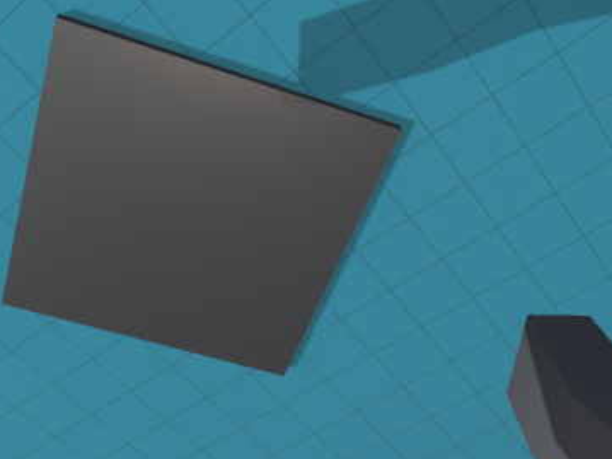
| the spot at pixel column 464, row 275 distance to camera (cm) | 18.9 |
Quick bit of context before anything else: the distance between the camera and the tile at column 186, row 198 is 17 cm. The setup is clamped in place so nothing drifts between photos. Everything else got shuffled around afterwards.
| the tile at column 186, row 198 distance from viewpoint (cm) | 17 |
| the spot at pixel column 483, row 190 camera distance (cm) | 17.7 |
